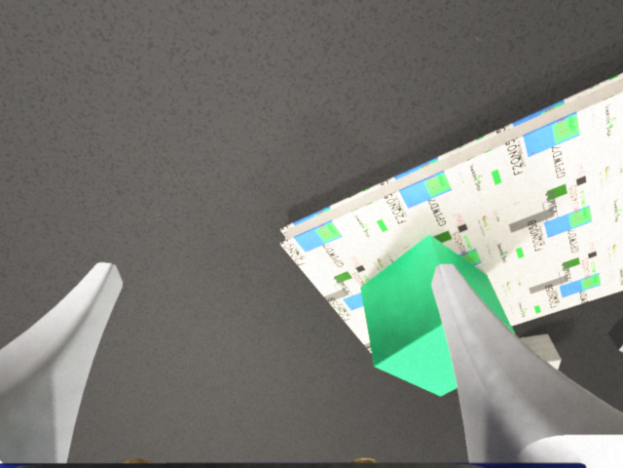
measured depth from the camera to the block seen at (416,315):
0.2 m.
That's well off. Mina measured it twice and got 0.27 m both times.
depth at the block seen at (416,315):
0.27 m.
